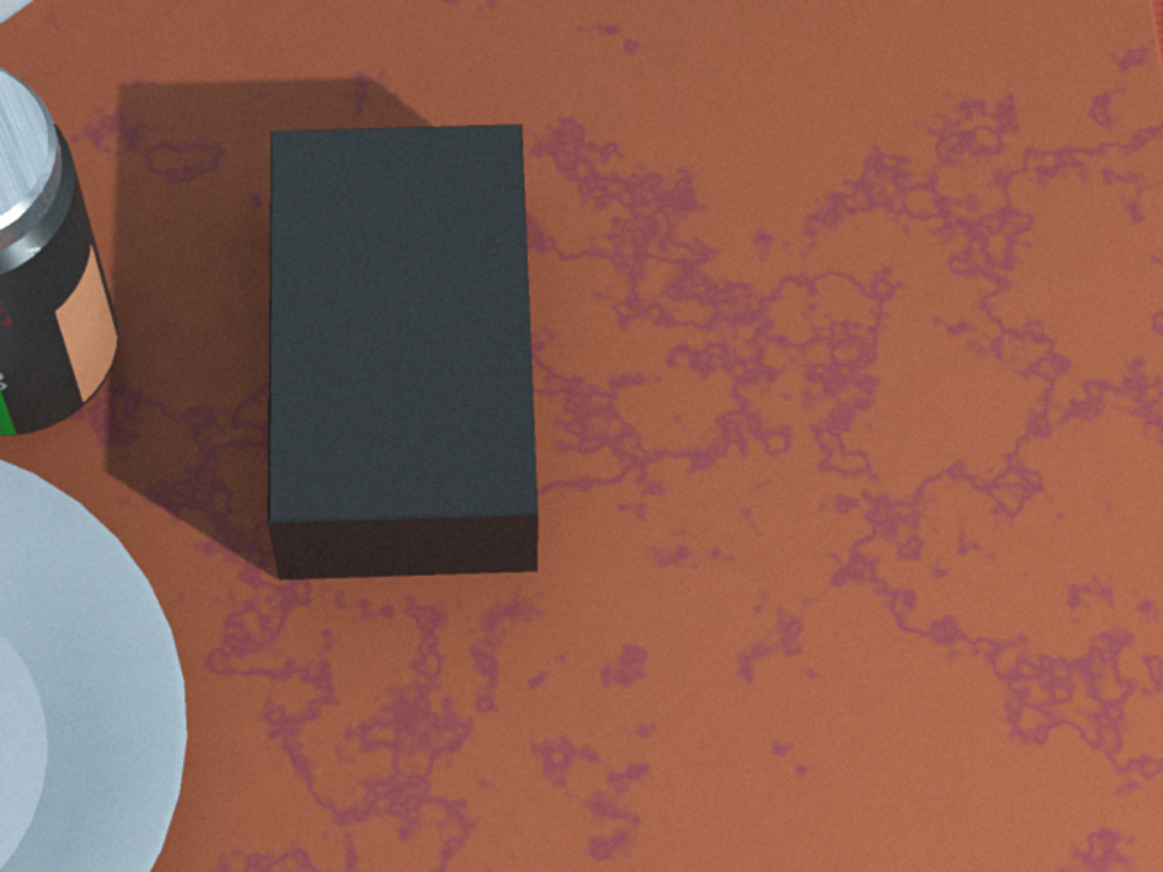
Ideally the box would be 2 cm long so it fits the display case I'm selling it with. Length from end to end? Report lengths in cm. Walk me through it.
Distance from the camera: about 87.7 cm
Edge pixels: (392, 128), (404, 574)
Span in the image = sqrt((404 - 392)^2 + (574 - 128)^2) = 446 px
Focal length: about 2740 px
Physical span = distance from the camera * span in the image / focal length = 87.7 * 446 / 2740 = 14.3 cm
